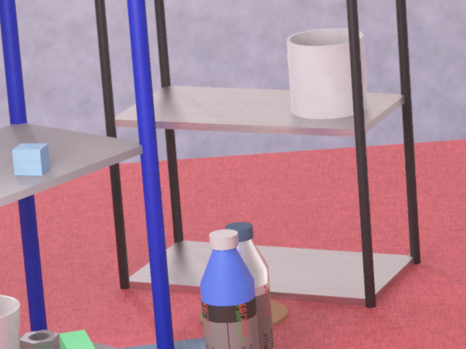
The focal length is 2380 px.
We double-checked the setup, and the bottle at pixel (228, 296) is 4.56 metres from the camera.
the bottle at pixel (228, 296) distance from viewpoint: 4.56 metres
